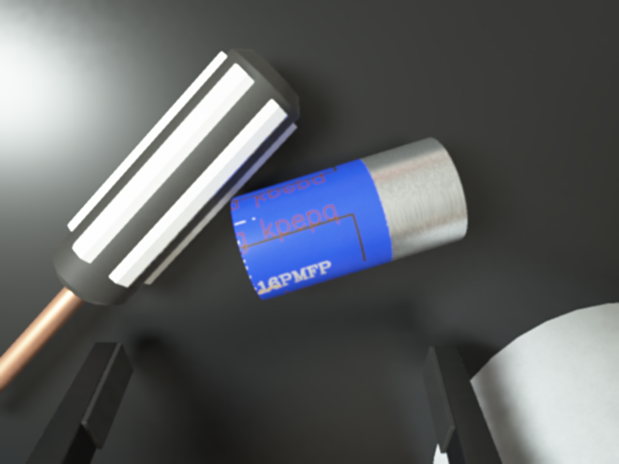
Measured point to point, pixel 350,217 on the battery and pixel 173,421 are 3.4 inches apart.
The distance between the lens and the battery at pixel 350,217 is 3.6 inches.
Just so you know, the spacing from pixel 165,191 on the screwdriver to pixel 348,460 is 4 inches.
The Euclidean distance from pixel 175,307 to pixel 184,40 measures 2.8 inches.
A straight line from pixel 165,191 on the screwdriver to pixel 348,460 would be 4 inches long.
